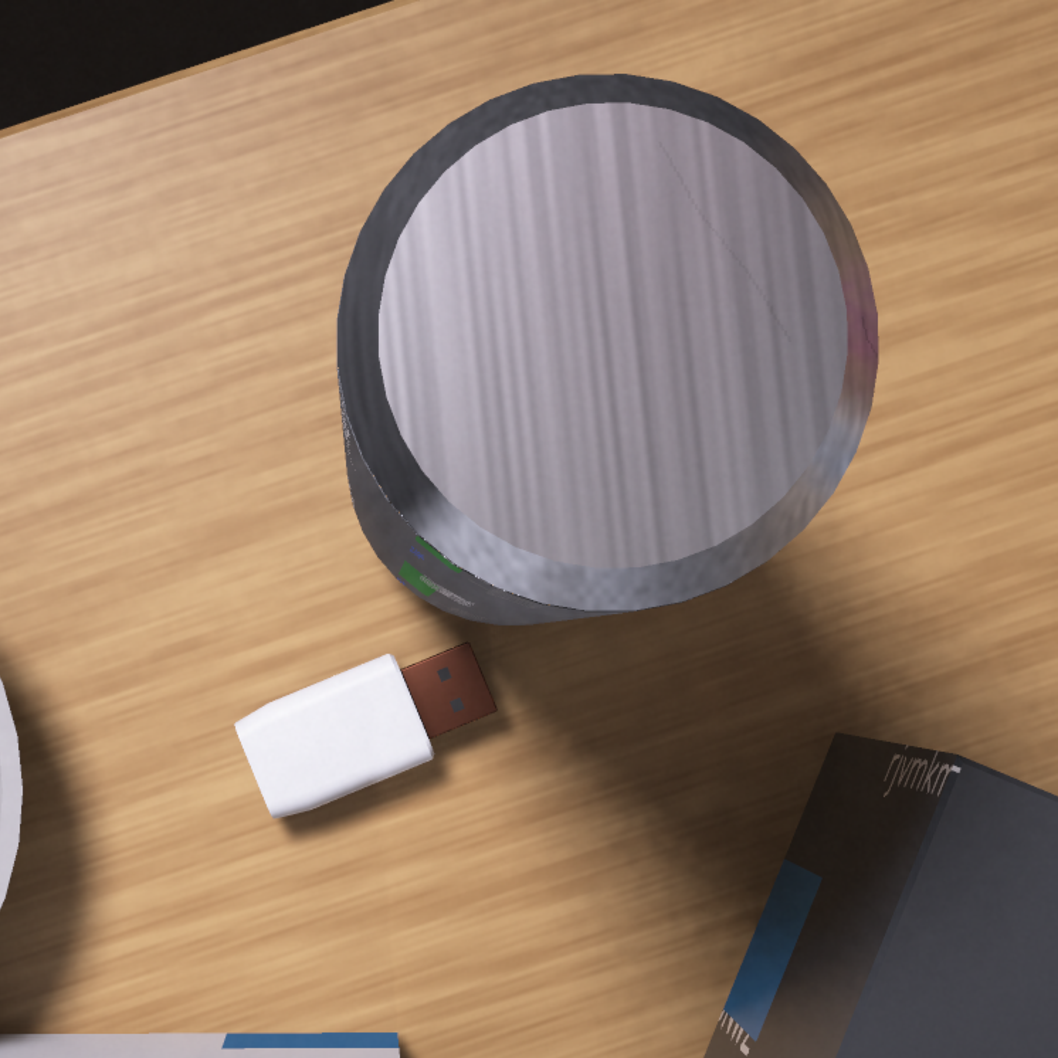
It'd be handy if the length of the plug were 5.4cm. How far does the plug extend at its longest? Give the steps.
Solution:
Distance from the camera ≈ 31.1 cm
Edge pixels: (252, 771), (483, 676)
Apparent span = √((483 − 252)² + (771 − 676)²) = 250 px
Focal length ≈ 1960 px
Actual span = distance from the camera × apparent span ÷ focal length = 31.1 × 250 ÷ 1960 = 4.0 cm
